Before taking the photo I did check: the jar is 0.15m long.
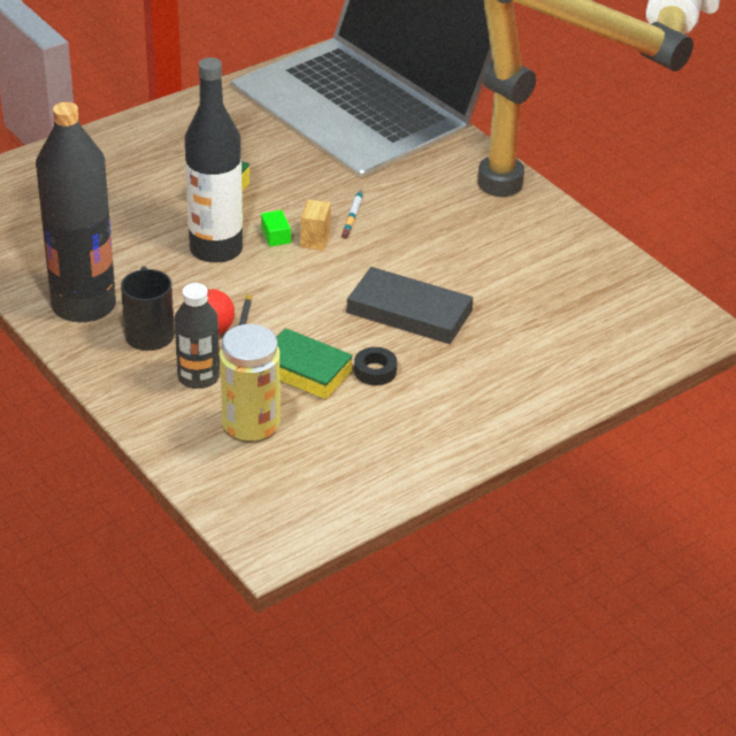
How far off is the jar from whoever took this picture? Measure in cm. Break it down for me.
Physical span ≈ 15.0 cm (given)
Opposite edges: (249, 324), (249, 439)
Span in pixels = 439 − 324 = 115 px
Focal length ≈ 1840 px
Distance = focal length × physical span ÷ span in pixels = 1840 × 15.0 ÷ 115 = 240.0 cm
